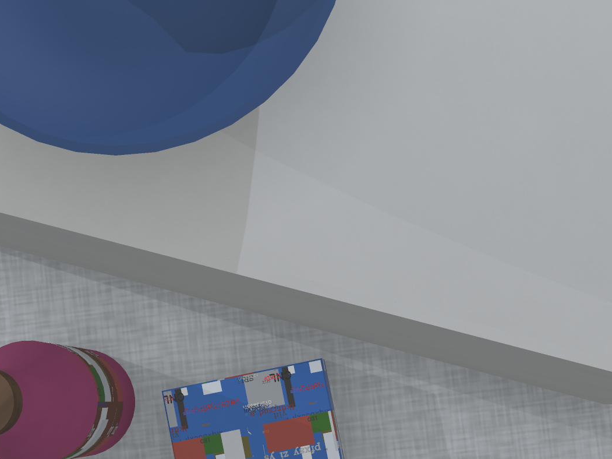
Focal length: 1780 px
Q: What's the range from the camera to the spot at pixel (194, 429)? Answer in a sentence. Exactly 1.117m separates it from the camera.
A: The camera depth at the spot at pixel (194, 429) is 1.117m.
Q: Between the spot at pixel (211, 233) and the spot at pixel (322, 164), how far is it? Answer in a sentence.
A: The segment joining the spot at pixel (322, 164) and the spot at pixel (211, 233) has a length of 0.049m.
